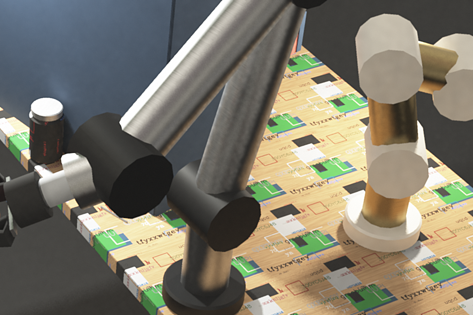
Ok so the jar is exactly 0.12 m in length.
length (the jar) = 0.12 m.
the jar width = 0.06 m.
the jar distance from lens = 2.71 m.
